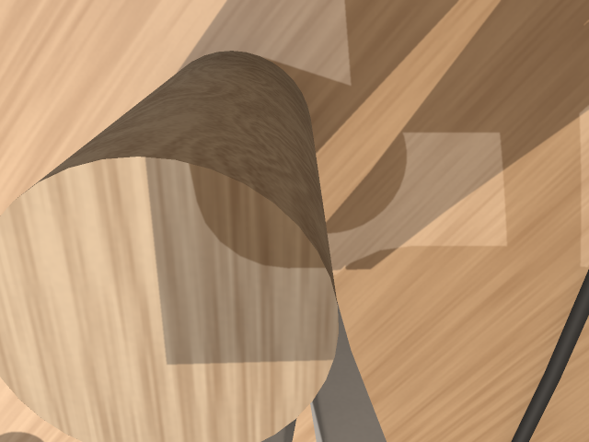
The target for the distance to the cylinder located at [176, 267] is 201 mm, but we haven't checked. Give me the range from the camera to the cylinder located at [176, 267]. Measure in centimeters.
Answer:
4.4 cm.
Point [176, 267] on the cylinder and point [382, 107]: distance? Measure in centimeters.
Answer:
7.5 cm.
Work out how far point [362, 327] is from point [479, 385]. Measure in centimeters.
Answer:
3.7 cm.
